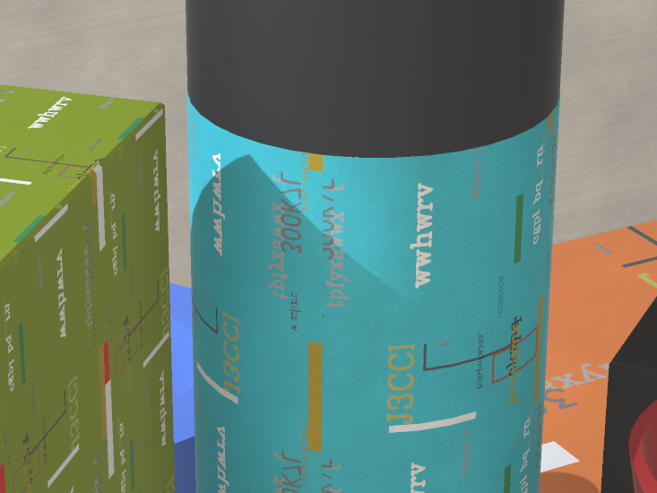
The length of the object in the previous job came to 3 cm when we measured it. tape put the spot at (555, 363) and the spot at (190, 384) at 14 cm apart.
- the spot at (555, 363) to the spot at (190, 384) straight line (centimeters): 14
